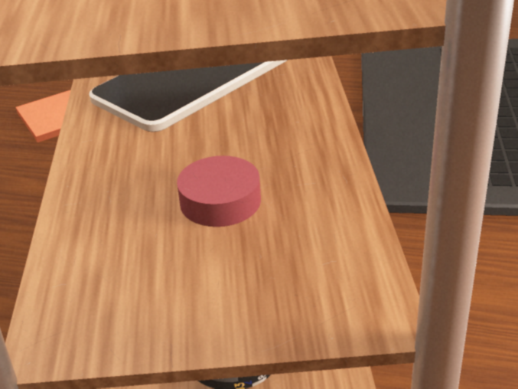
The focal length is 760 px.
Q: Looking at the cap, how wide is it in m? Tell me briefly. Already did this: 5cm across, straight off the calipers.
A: The true width of the cap is 0.05 m.
